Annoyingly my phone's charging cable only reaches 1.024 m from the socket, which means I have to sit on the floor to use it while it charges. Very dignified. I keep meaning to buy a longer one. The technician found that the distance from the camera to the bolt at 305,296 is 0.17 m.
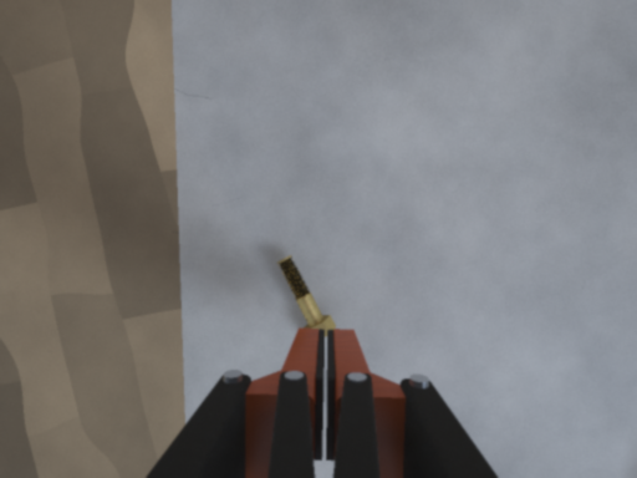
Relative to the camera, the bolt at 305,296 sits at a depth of 0.17 m.
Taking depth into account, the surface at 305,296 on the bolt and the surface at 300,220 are 0.036 m apart.
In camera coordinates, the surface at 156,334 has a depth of 0.182 m.
